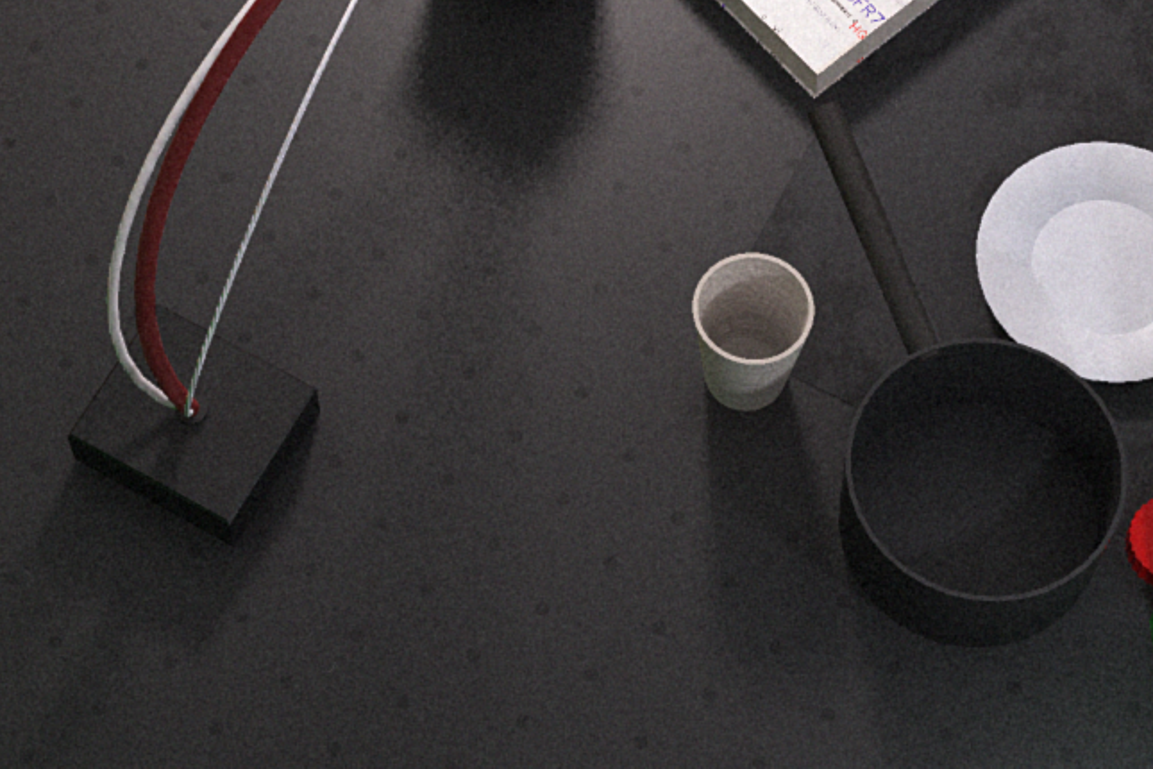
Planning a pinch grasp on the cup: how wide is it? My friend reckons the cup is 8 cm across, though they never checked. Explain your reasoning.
Depth ~ 223.8 cm
Edge pixels: (698, 332), (807, 332)
Size in pixels = 807 - 698 = 109 px
Focal length ~ 3550 px
Actual size = depth * size in pixels / focal length = 223.8 * 109 / 3550 = 6.9 cm
